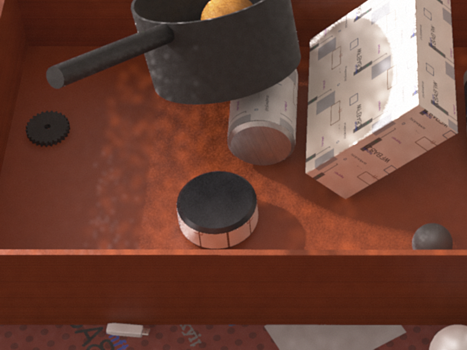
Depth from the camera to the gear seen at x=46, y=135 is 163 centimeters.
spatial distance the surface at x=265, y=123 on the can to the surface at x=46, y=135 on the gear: 26 centimeters.
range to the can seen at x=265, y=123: 156 centimeters.
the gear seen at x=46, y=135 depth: 163 centimeters.
